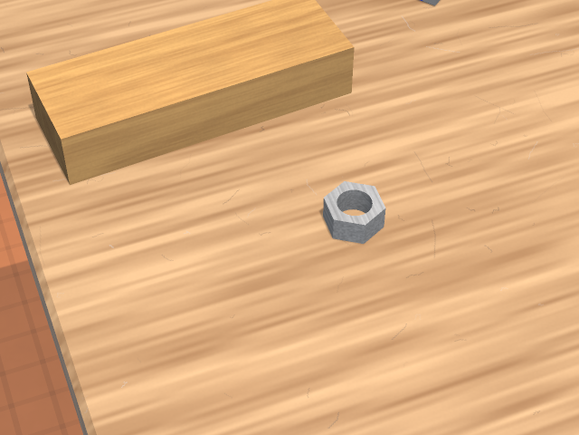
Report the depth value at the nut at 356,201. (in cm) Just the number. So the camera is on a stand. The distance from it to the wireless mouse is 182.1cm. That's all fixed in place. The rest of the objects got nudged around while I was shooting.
34.6

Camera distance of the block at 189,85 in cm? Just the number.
35.7

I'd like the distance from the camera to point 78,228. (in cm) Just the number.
34.3

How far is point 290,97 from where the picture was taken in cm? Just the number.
37.3

